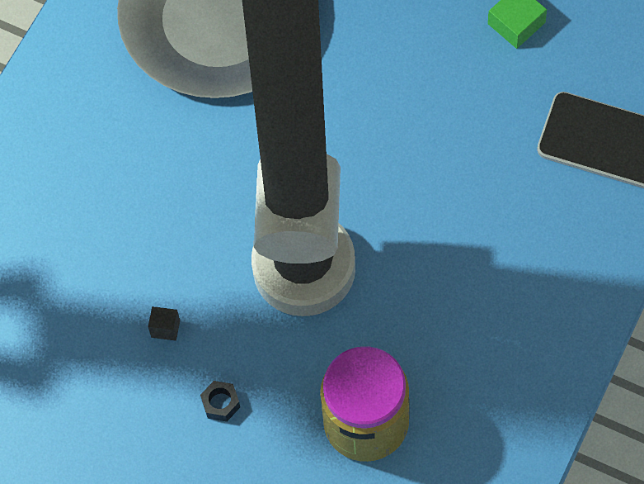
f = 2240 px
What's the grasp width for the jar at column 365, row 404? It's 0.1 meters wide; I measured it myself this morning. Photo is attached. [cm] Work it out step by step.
Actual size = 10.0 cm, as given
There's nothing to calculate: the width is 10.0 cm.
